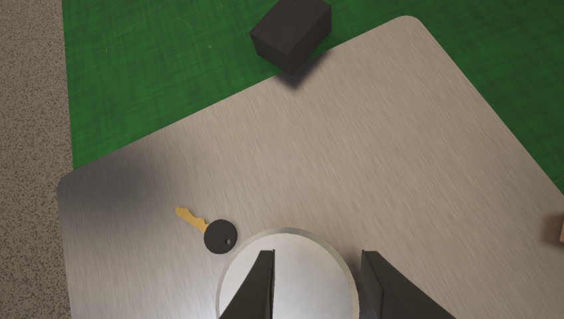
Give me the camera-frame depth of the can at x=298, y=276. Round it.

16 cm

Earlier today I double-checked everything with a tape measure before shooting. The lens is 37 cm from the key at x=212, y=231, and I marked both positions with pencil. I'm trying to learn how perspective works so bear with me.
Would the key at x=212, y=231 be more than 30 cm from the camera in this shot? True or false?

True

